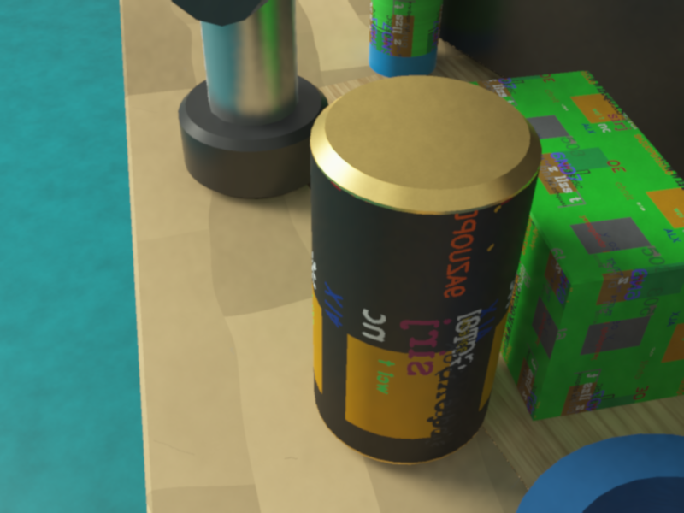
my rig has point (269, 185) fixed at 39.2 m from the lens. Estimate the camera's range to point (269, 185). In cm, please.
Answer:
It looks closer to 39.2 centimeters, so I'd double-check that 39.2 m.
